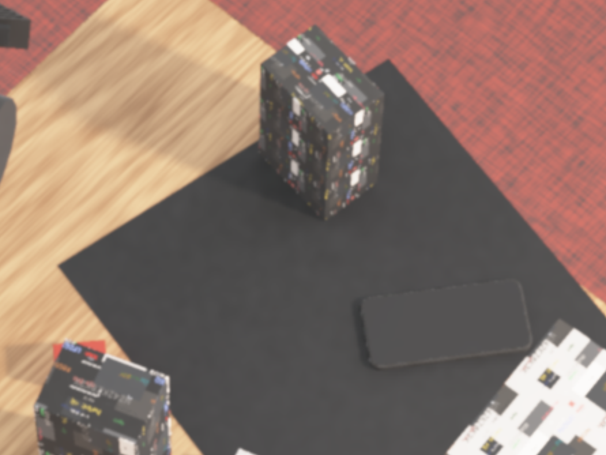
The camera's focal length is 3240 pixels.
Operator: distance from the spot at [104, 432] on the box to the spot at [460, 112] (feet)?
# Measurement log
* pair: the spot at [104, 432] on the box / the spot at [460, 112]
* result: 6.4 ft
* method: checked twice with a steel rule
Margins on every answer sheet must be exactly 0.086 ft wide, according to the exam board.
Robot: 6.4 ft
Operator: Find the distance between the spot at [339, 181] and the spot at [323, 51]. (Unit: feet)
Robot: 0.6 ft
